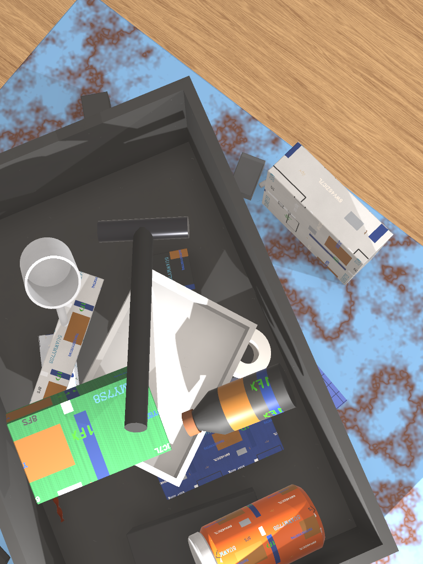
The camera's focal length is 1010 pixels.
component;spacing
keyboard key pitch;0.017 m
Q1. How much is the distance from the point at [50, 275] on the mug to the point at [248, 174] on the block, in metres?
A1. 0.32 m

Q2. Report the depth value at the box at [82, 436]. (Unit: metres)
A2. 1.13 m

